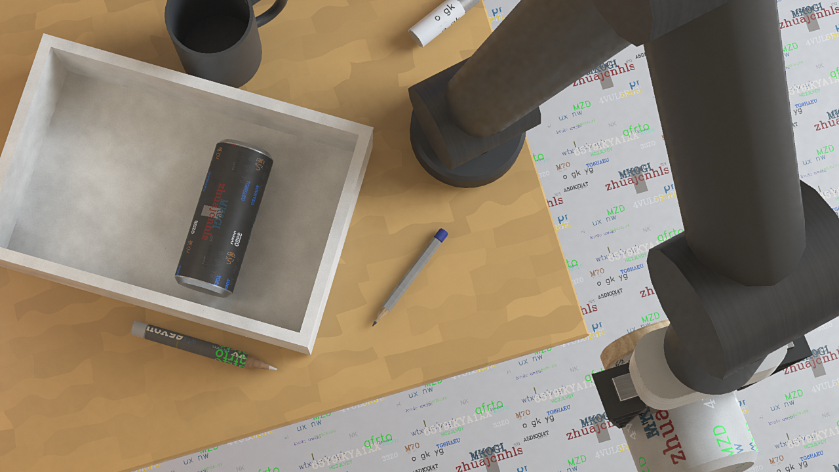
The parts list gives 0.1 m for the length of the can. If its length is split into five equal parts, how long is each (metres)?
0.02 m
